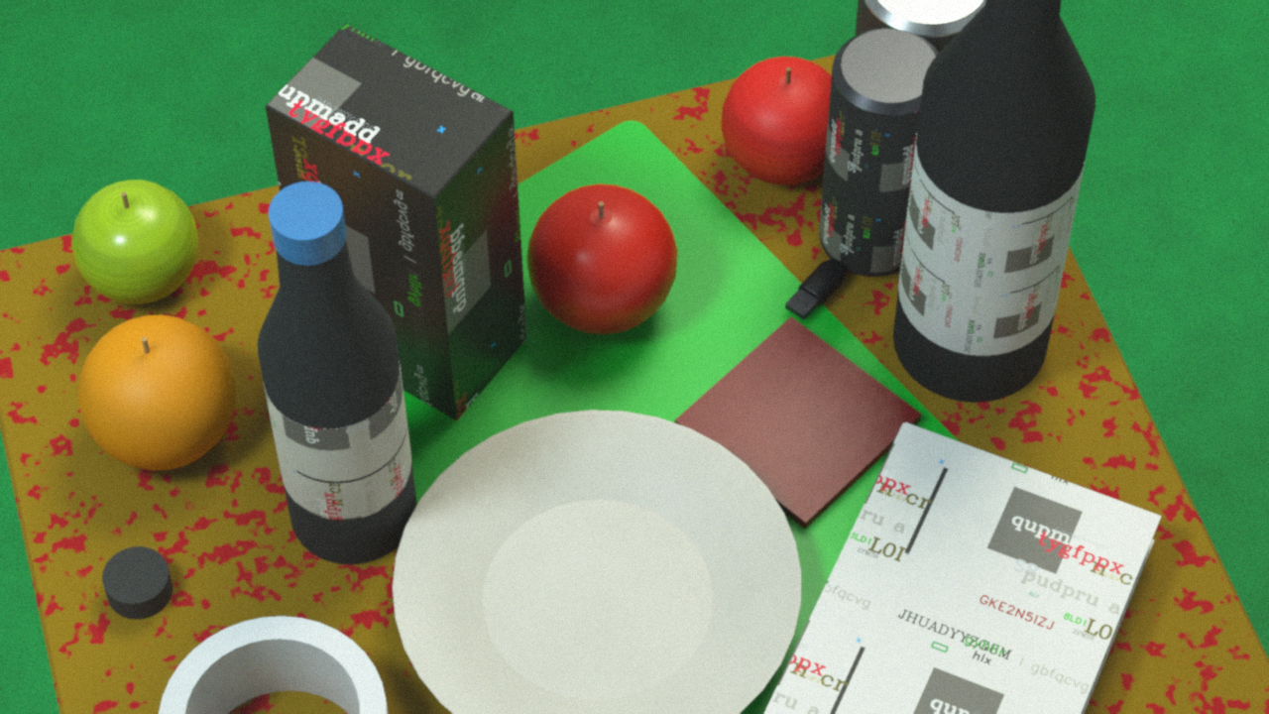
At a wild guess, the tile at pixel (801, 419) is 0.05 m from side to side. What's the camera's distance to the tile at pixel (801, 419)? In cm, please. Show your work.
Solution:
Physical span ≈ 8.4 cm
Opposite edges: (735, 366), (863, 472)
Span in pixels = √((863 - 735)² + (472 - 366)²) = 166 px
Focal length ≈ 2880 px
Distance = focal length × physical span / span in pixels = 2880 × 8.4 / 166 = 145.7 cm
